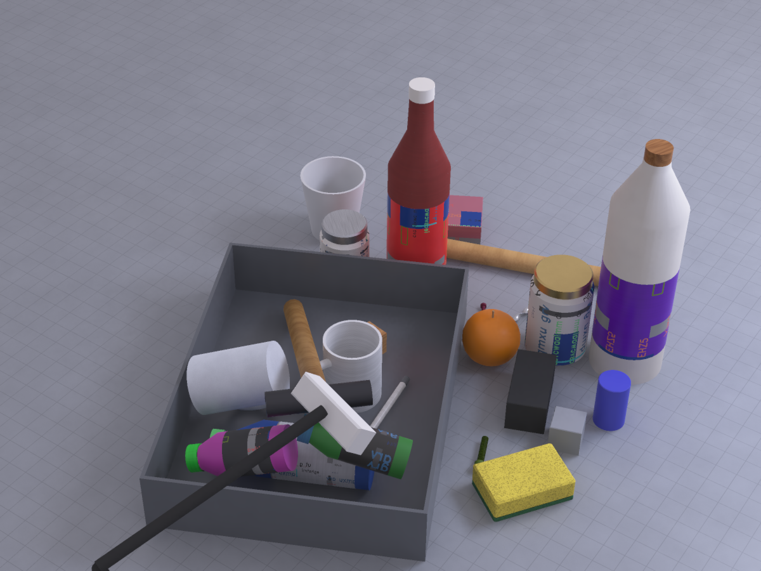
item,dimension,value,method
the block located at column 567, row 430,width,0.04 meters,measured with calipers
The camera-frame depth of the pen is 1.75 meters.
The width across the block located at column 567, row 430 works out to 0.04 meters.
